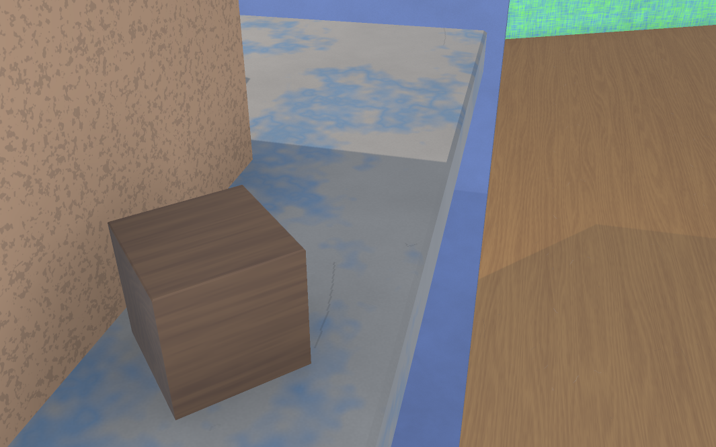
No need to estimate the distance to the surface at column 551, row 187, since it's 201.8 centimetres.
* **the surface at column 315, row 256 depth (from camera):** 26.6 centimetres
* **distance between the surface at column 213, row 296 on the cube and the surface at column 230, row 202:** 4 centimetres
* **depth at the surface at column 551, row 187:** 201.8 centimetres
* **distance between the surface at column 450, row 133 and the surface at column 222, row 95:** 12.6 centimetres
